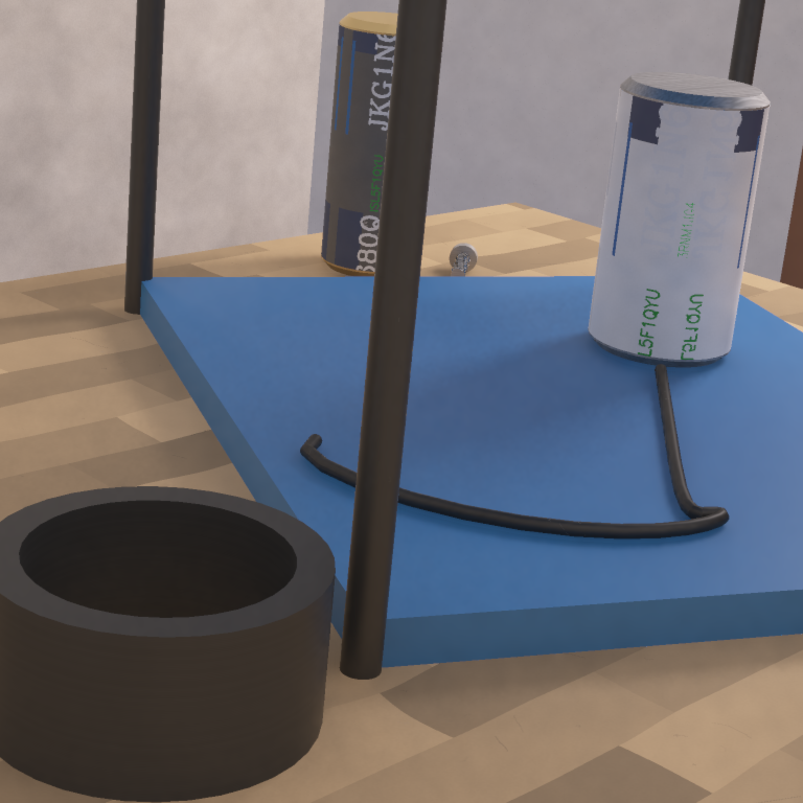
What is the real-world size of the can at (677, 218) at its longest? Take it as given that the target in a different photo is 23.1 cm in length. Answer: 13.1 cm
